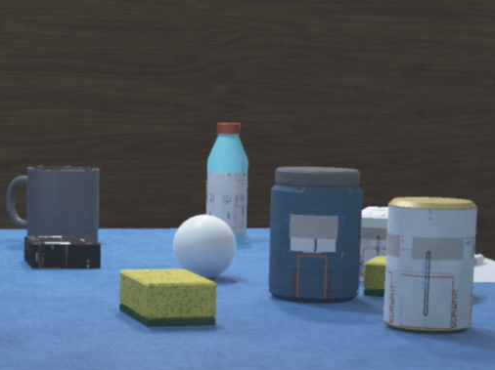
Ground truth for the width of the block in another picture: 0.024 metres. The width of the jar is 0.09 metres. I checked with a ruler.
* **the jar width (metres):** 0.09
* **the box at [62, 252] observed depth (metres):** 1.72
